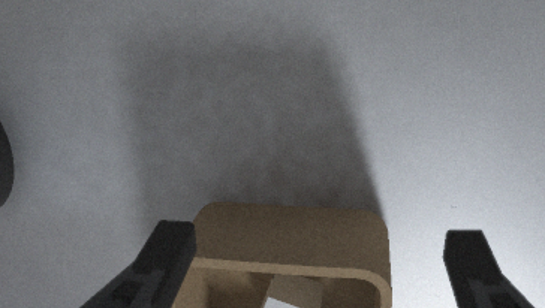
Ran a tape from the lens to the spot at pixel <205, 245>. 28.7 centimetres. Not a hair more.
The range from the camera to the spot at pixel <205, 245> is 28.7 centimetres.
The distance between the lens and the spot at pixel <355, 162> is 31.3 centimetres.
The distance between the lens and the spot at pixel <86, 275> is 38.3 centimetres.
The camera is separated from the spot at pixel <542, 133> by 28.7 centimetres.
